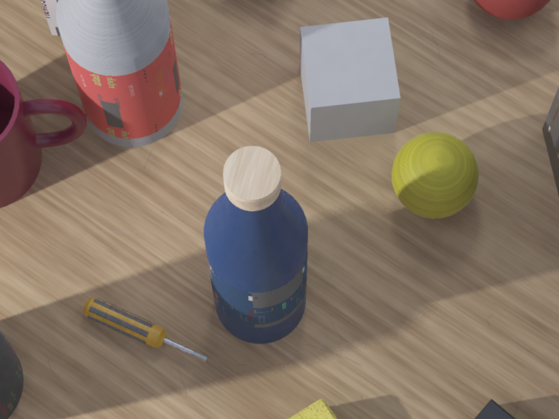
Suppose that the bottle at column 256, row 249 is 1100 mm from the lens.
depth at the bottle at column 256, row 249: 1100 mm
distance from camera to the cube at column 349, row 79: 1294 mm
